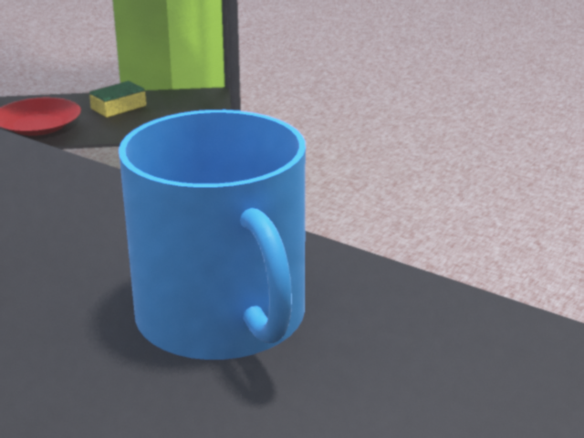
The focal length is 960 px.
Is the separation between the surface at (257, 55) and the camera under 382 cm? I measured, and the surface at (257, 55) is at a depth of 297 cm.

Yep.

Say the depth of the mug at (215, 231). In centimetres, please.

44.3

